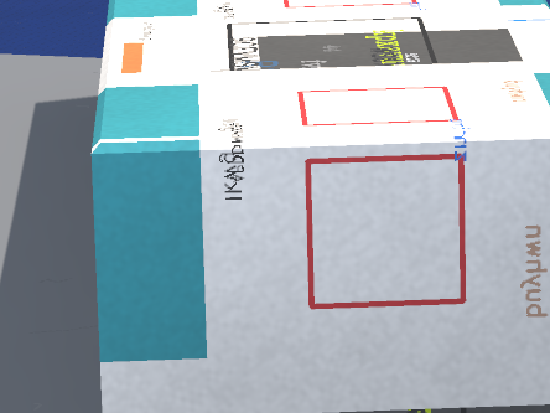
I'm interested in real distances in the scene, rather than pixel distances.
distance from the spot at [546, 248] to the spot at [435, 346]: 1.4 cm
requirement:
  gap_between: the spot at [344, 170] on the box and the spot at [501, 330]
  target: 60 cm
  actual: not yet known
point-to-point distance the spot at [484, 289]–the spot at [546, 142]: 1.5 cm
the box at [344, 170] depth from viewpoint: 29 cm
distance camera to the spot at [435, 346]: 29.5 cm
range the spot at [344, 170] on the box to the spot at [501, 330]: 2.1 cm
